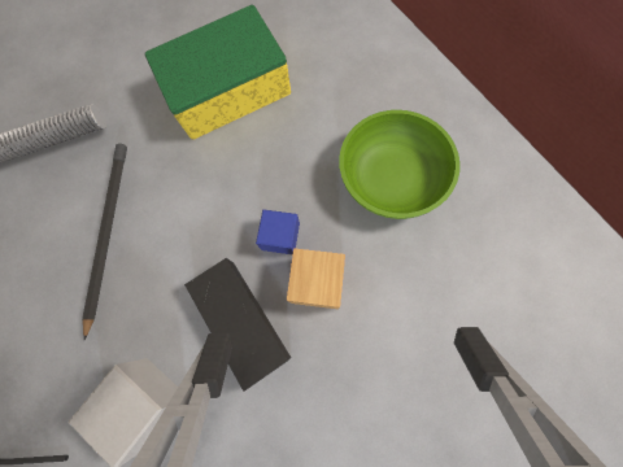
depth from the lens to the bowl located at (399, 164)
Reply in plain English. Along the camera's viewing axis, the bowl located at (399, 164) is 24.7 cm out.
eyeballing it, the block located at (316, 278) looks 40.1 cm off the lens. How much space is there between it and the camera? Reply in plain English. The scene depth at the block located at (316, 278) is 19.9 cm.
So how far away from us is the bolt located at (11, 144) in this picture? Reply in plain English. In camera coordinates, the bolt located at (11, 144) has a depth of 24.5 cm.
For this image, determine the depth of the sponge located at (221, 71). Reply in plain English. The distance between the lens and the sponge located at (221, 71) is 23.2 cm.
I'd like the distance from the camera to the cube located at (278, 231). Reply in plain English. The scene depth at the cube located at (278, 231) is 21.6 cm.
